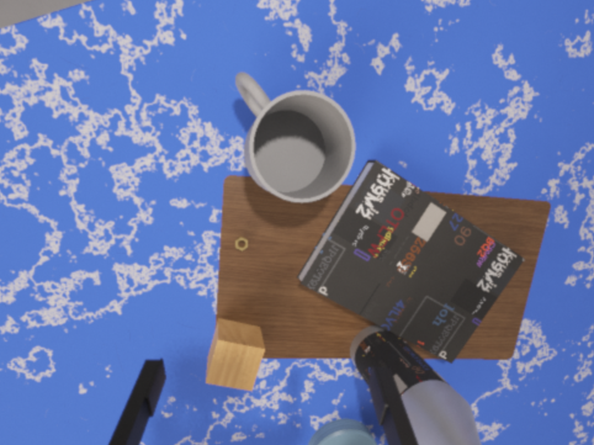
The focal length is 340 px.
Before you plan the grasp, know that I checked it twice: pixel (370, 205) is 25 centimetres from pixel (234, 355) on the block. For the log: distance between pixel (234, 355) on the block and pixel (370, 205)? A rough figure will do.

The vector from pixel (234, 355) on the block to pixel (370, 205) has a length of 25 centimetres.

